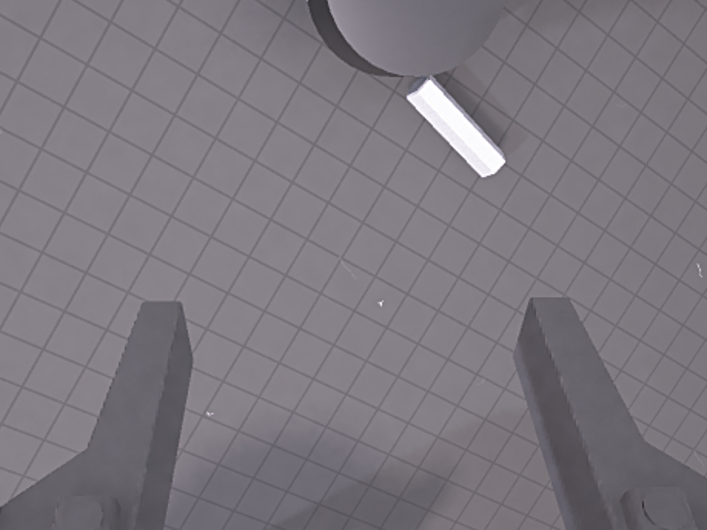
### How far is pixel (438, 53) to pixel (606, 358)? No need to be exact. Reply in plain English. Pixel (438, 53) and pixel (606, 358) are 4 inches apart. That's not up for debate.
Straight line: 4 inches.

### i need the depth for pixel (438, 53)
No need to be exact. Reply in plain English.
The depth is 5 inches.

